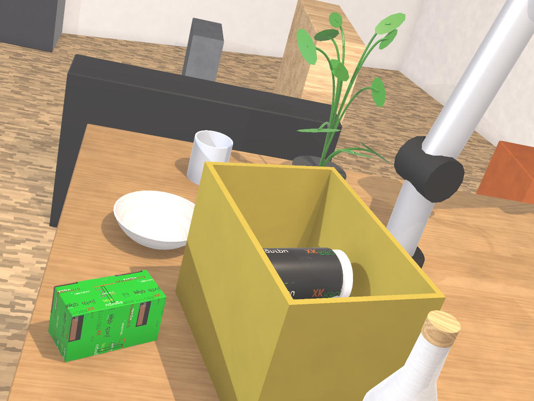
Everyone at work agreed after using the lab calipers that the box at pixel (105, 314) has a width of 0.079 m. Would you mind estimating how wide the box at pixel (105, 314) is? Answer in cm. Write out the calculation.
True size ≈ 7.9 cm (from the question)
No estimate is needed, so the answer is 7.9 cm.
